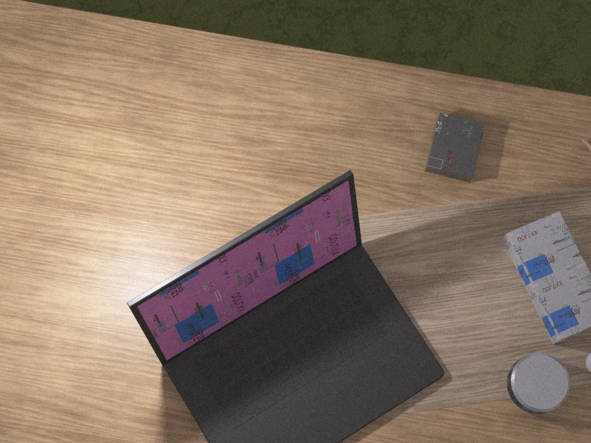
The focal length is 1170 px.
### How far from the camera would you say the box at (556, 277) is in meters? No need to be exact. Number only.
1.7

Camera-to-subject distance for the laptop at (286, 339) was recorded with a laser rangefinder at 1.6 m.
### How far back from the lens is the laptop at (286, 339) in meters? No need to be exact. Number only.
1.6

